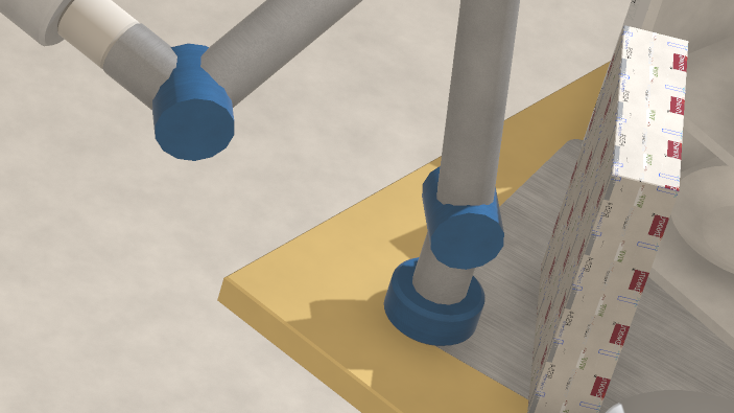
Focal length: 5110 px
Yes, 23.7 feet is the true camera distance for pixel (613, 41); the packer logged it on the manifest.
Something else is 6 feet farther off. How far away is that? That would be 29.7 feet.
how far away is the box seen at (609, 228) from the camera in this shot 16 feet from the camera.
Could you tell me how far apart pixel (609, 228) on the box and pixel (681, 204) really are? It comes to 1.4 feet.
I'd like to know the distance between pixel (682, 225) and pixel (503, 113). 1.3 feet
